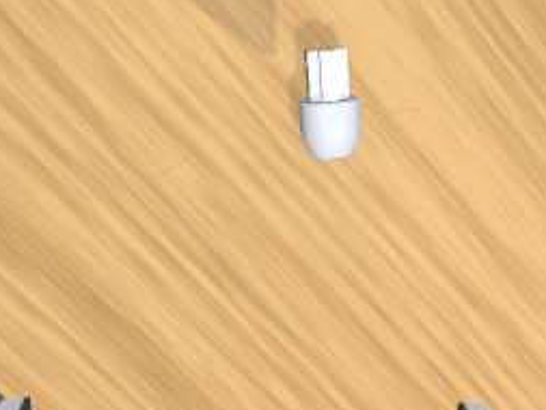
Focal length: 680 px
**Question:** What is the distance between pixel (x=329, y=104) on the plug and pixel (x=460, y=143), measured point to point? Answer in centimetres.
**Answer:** 5

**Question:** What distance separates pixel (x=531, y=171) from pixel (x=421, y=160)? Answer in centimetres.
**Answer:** 3.7

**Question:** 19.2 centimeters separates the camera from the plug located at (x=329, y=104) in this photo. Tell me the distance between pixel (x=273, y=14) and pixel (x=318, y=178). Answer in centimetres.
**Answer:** 5.3

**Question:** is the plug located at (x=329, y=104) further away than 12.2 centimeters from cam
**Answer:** Yep.

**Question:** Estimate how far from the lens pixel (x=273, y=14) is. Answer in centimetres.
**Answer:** 19.5

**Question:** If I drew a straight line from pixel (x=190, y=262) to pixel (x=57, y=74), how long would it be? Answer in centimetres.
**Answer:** 7.2

